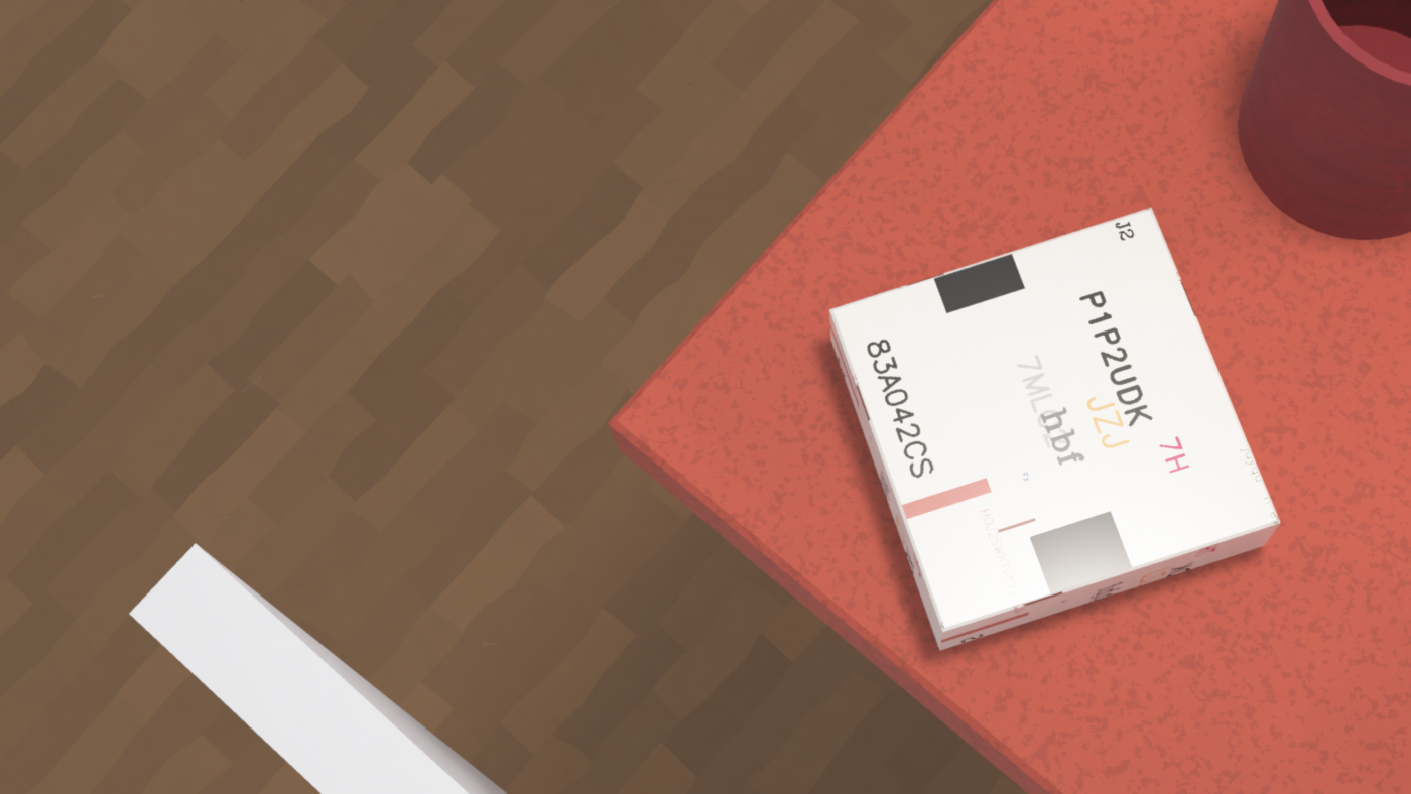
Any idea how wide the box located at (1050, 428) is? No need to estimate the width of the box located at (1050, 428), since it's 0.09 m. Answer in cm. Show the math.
True size ≈ 9.0 cm, as given
Answer: 9.0 cm
